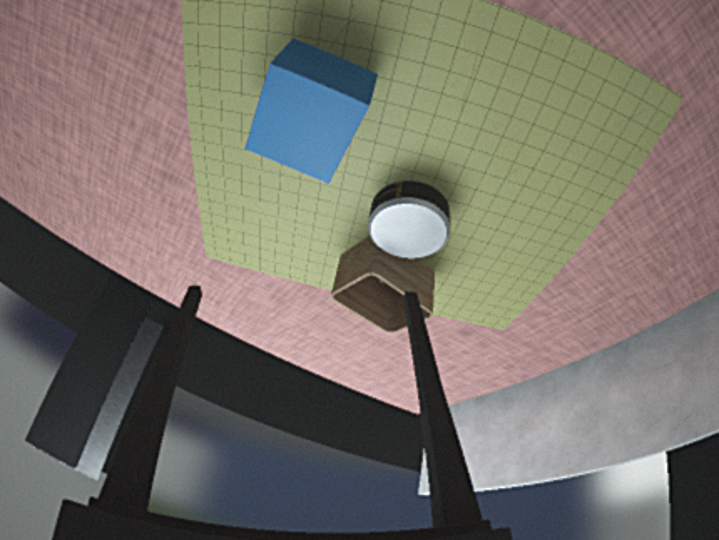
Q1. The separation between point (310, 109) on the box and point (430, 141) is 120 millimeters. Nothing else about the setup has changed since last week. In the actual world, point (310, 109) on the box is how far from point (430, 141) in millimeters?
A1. 120 millimeters

